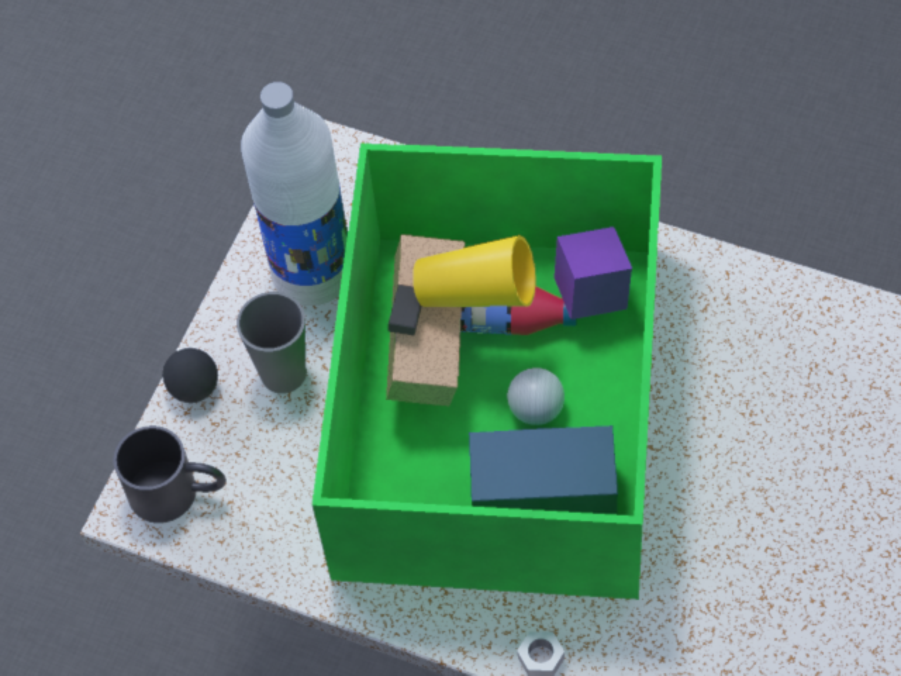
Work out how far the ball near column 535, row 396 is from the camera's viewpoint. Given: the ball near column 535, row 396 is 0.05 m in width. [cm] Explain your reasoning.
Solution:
Actual size ≈ 5.0 cm (as stated)
Endpoints: (508, 396), (563, 396)
Size in the image = 563 - 508 = 55 px
Focal length ≈ 2230 px
Depth = focal length × actual size / size in the image = 2230 × 5.0 / 55 = 202.7 cm
